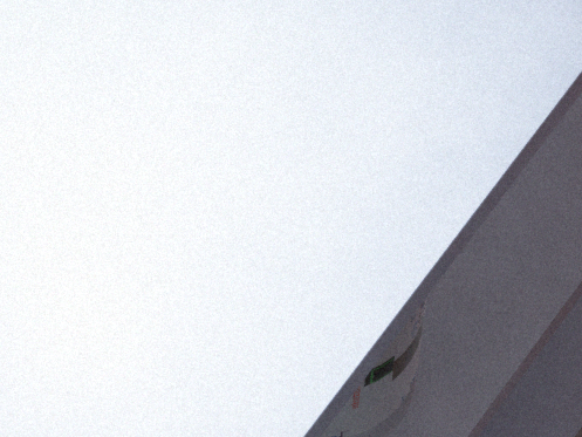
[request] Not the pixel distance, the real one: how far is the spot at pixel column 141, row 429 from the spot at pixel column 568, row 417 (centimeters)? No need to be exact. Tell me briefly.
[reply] Just about 38 cm.
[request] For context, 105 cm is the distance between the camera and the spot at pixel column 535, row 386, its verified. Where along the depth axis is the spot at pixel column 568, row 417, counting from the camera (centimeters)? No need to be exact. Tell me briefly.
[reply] 105 cm from the camera.
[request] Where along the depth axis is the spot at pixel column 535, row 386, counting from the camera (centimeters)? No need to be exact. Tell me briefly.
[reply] 105 cm from the camera.
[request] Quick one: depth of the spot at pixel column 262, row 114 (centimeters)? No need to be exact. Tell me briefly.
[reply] 72 cm.
